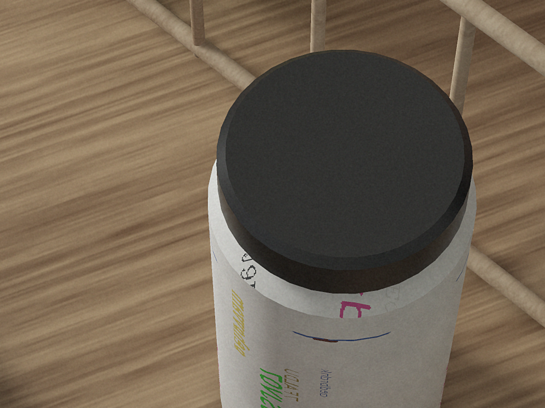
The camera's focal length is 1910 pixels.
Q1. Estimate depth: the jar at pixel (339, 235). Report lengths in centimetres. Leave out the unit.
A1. 39.8

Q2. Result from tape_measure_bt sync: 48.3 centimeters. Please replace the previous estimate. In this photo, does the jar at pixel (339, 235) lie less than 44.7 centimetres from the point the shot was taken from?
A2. nope

